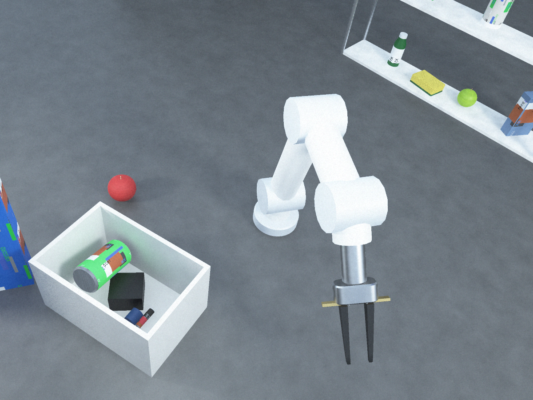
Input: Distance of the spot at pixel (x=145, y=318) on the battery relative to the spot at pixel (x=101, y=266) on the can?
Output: 15.5 centimetres
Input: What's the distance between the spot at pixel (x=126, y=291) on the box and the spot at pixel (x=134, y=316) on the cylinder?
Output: 5.7 centimetres
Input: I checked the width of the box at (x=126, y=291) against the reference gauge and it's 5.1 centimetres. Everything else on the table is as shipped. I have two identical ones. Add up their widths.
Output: 10.2 centimetres
